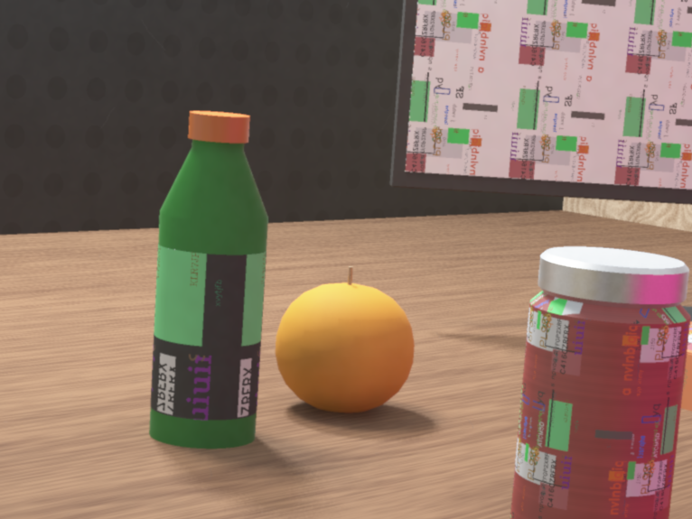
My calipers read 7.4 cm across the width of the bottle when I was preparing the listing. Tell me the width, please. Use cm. 7.4
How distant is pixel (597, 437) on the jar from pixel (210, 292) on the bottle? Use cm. 40
